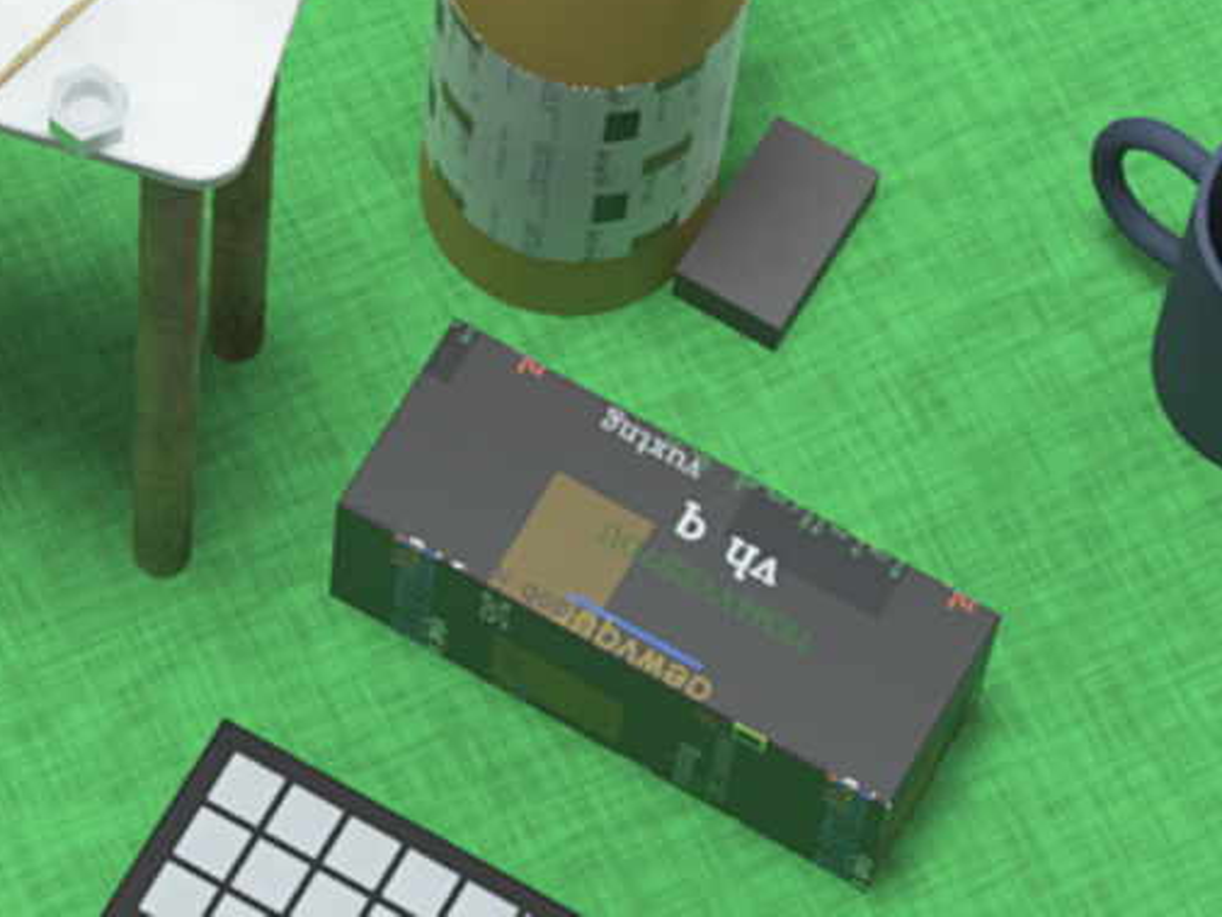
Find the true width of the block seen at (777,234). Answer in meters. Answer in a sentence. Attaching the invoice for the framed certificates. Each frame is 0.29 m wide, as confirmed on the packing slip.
In reality, the block seen at (777,234) is 0.04 m wide.

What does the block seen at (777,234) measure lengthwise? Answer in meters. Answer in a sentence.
The span of the block seen at (777,234) along its longest direction is 0.06 m.

